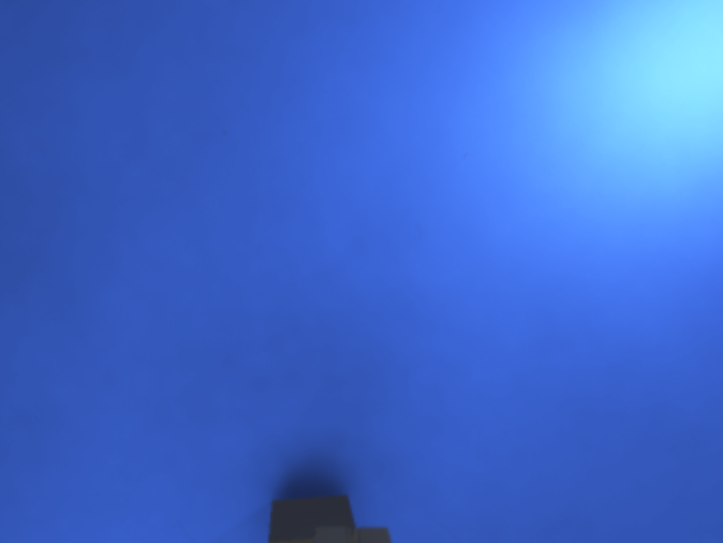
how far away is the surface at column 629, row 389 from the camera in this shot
25.4 cm
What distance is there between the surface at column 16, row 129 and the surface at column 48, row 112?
1.4 cm
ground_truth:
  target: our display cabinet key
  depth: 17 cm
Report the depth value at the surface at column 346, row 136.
24.1 cm
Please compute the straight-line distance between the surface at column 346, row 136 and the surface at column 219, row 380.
11.1 cm
